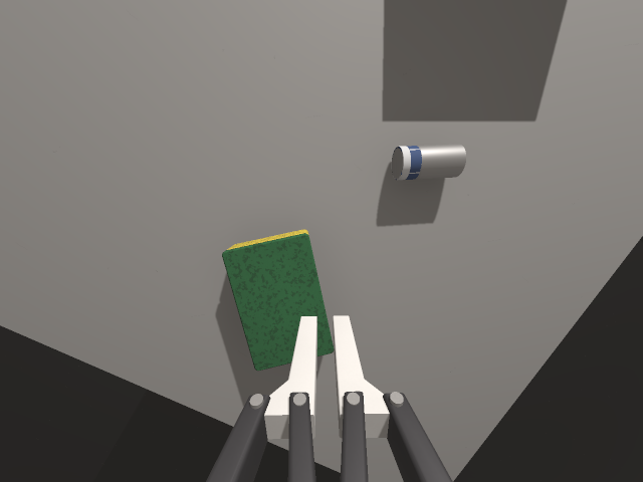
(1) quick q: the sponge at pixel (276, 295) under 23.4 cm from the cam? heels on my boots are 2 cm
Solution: Yes
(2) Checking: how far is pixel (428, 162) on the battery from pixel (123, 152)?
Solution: ~23.6 cm
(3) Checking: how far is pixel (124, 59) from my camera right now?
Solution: ~18.4 cm
